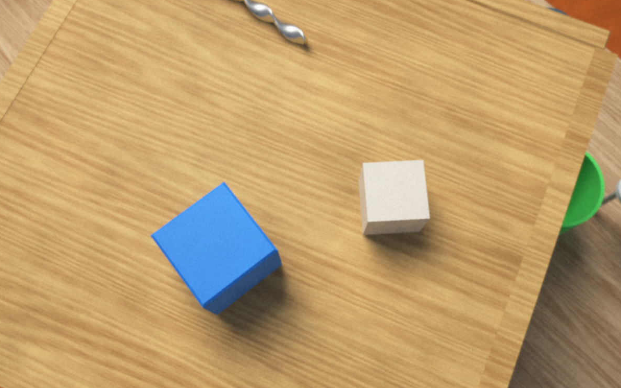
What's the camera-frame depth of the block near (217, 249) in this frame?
0.273 metres from the camera.
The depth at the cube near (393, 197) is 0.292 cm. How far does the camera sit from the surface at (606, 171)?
About 0.626 metres from the camera.
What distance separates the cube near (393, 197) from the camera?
About 0.292 metres, going by the photo. Is 0.292 cm a typo?
